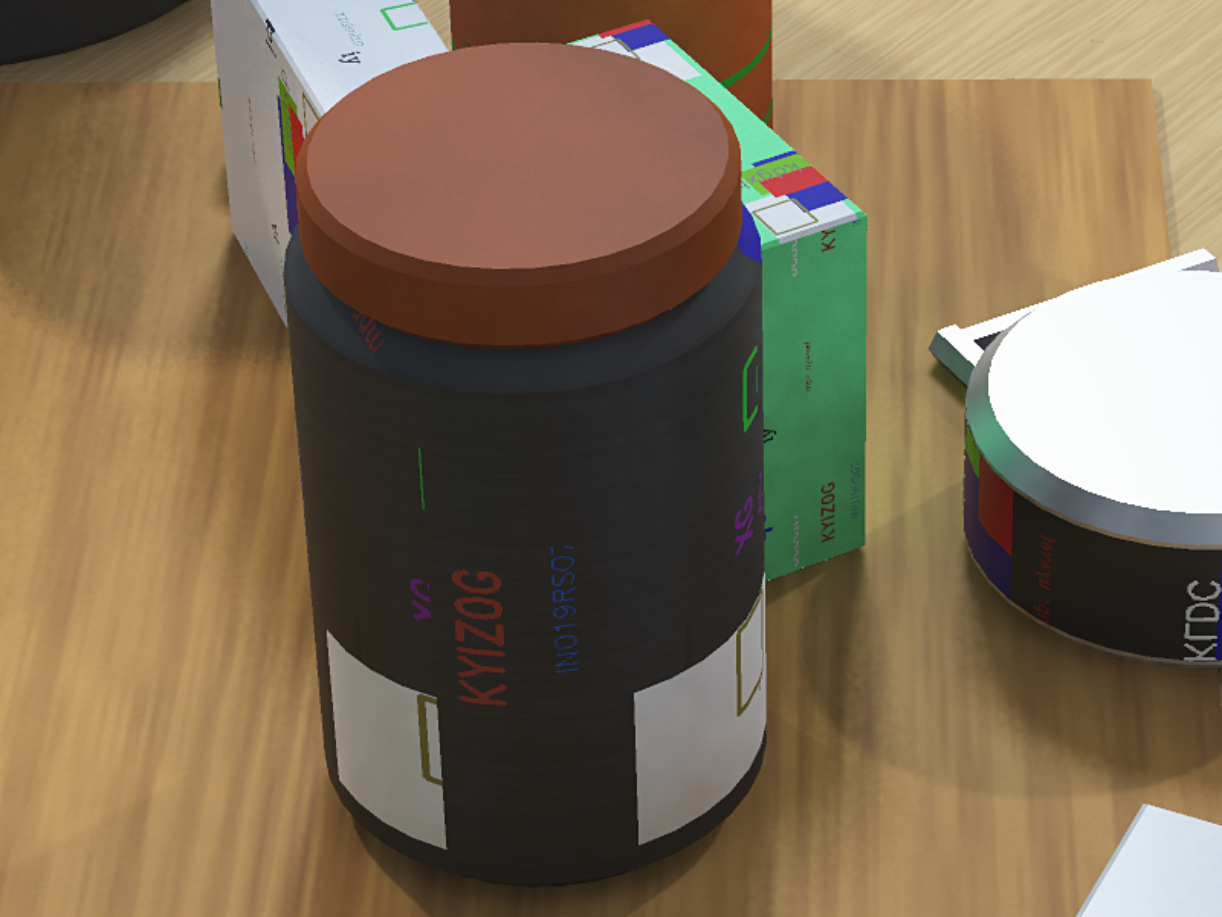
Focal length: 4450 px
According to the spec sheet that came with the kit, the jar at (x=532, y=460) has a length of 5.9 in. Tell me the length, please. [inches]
5.9 in
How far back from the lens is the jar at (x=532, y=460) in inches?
29.2 in
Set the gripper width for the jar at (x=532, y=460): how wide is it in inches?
3.2 in
